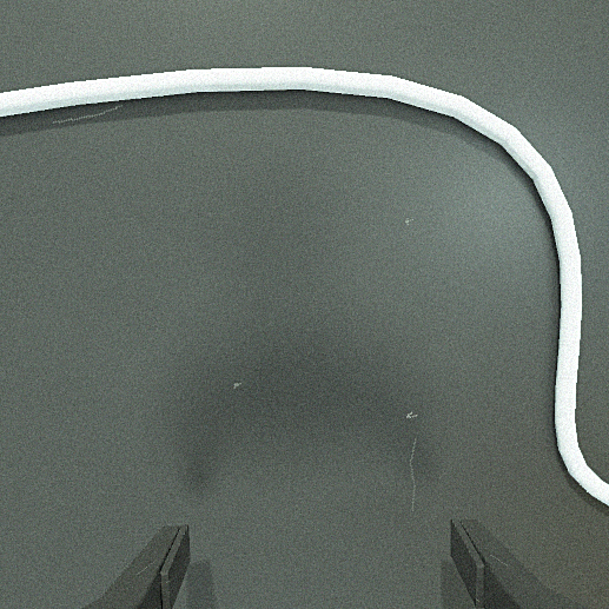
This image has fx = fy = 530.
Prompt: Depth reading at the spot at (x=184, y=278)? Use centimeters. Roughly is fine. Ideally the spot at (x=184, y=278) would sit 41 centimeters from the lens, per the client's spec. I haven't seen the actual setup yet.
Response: 17 centimeters

